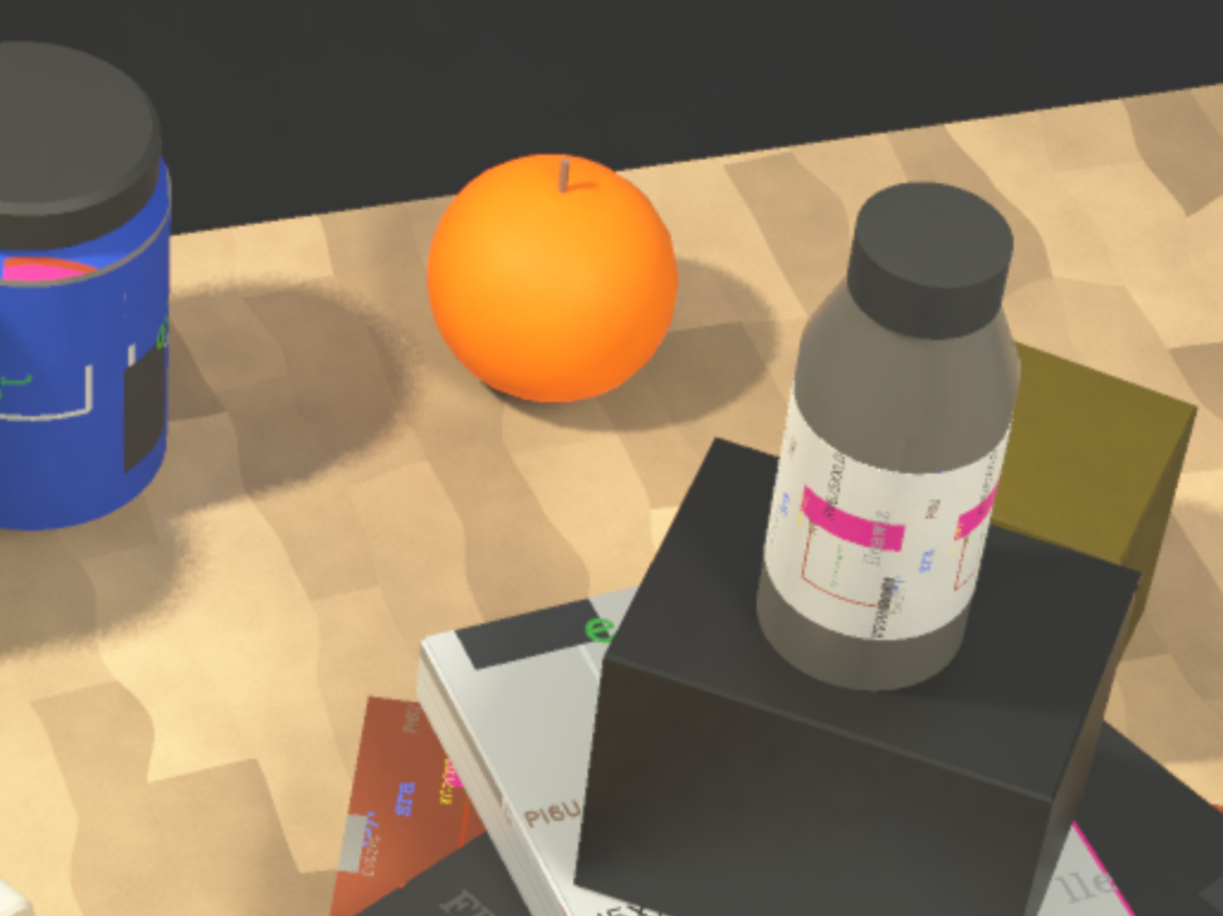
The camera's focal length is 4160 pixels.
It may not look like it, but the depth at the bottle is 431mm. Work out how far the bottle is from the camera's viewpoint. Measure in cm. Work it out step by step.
Distance from the camera ≈ 43.1 cm (as stated)
Answer: 43.1 cm
